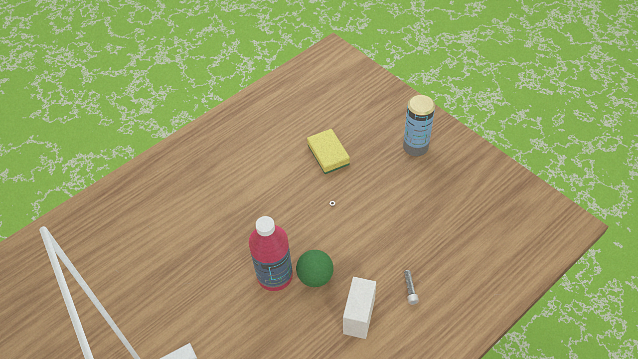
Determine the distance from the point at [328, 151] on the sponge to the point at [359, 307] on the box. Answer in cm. 37.2 cm
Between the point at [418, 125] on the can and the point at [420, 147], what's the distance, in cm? 6.8 cm
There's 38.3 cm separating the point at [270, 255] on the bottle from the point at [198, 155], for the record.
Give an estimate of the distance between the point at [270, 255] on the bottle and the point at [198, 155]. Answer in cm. 38.3 cm
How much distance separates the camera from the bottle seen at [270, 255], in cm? 103.3 cm
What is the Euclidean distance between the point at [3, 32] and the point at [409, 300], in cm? 237.1 cm
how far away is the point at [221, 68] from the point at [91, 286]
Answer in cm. 152 cm
